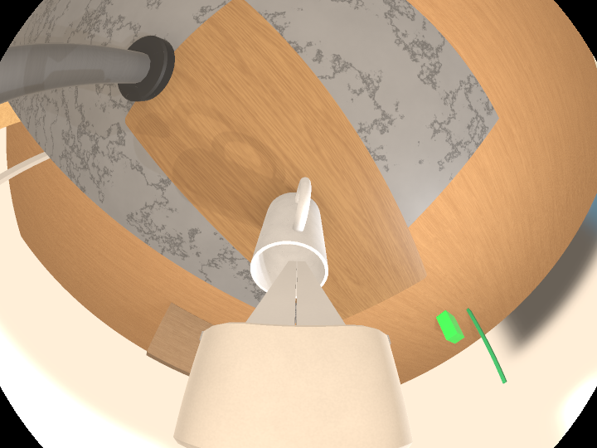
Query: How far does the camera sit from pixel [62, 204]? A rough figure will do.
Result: Approximately 129 cm.
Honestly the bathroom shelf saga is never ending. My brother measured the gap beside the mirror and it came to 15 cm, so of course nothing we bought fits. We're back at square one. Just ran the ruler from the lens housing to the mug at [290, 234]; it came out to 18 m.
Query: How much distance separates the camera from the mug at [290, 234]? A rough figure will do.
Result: It looks closer to 18 cm, so I'd double-check that 18 m.
